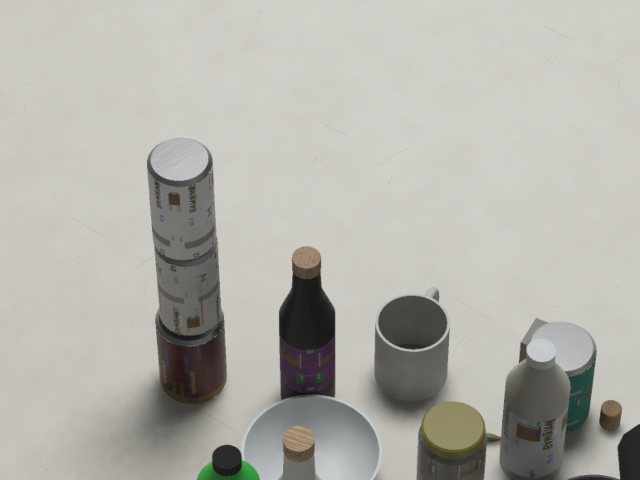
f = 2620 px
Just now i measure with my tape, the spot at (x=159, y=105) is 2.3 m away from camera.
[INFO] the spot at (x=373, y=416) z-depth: 2.1 m
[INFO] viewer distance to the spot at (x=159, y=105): 2.3 m
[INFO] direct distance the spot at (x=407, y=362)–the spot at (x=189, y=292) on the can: 0.2 m
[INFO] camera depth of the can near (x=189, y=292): 2 m
